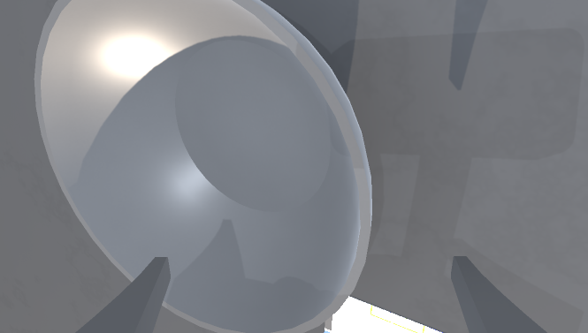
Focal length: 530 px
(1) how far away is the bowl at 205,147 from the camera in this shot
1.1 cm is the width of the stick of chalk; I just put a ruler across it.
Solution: 21.2 cm
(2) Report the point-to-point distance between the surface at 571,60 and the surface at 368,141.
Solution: 6.7 cm
